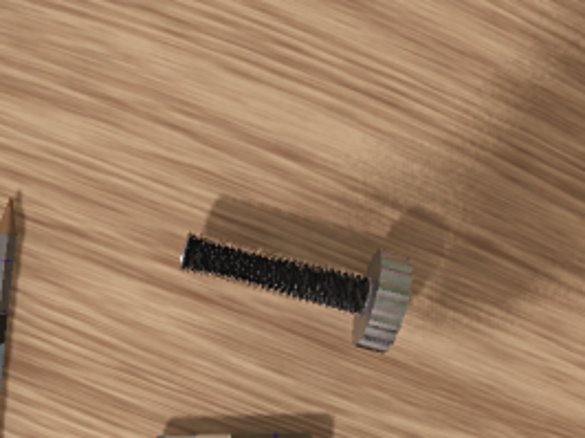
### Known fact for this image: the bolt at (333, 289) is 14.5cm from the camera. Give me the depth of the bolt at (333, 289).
14.5cm.

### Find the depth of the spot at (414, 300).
Roughly 15.9cm.

